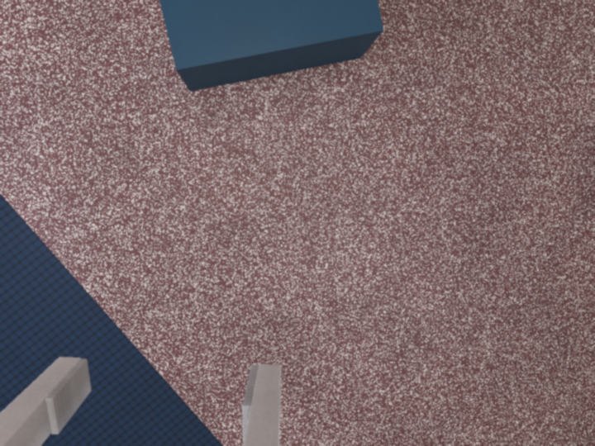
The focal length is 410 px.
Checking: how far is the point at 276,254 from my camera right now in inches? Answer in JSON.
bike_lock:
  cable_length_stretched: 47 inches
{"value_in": 13.7}
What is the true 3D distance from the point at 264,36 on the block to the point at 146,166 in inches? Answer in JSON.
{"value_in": 5.5}
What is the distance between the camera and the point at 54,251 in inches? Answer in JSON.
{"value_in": 13}
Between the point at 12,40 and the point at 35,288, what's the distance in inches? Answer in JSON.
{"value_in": 38}
